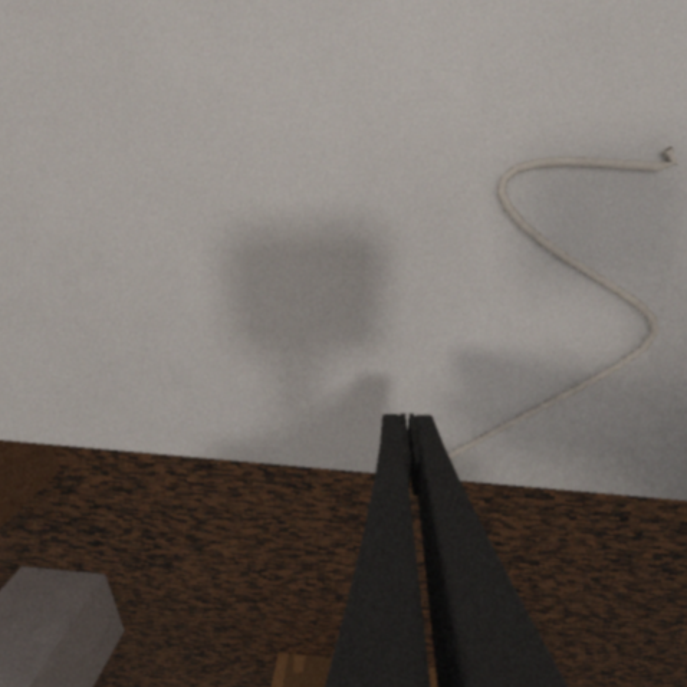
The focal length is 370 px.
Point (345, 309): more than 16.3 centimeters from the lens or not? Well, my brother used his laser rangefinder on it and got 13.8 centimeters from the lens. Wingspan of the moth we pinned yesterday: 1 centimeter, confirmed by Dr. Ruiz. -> No.
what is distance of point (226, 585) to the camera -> About 119.3 centimeters.
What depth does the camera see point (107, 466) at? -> About 101.2 centimeters.
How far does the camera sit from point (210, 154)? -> About 12 centimeters.
